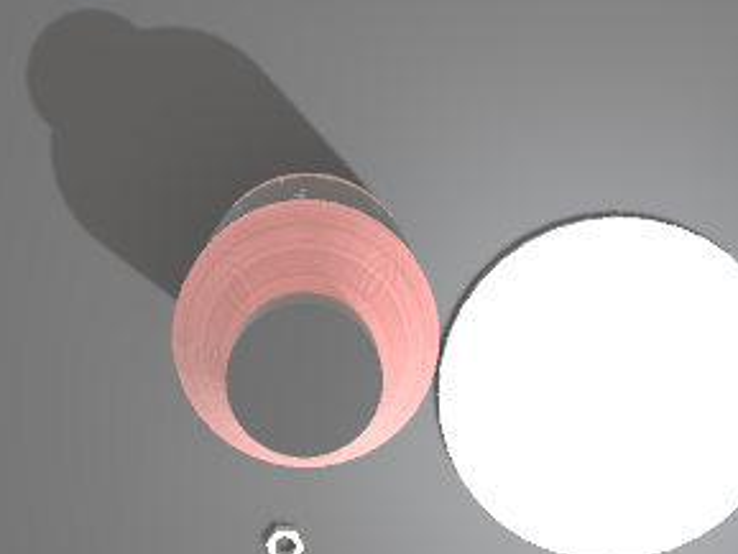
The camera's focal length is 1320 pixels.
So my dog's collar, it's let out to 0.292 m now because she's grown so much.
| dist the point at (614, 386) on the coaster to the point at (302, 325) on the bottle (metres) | 0.165 |
